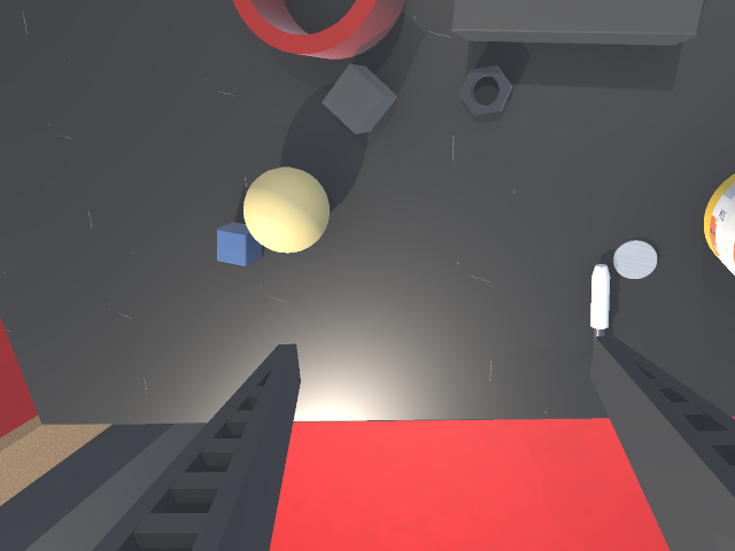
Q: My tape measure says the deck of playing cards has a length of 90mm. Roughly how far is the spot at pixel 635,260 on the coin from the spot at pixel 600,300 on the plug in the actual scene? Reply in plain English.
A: The distance is about 32mm.
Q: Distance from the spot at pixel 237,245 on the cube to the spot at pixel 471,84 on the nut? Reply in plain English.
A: It comes to 192mm.
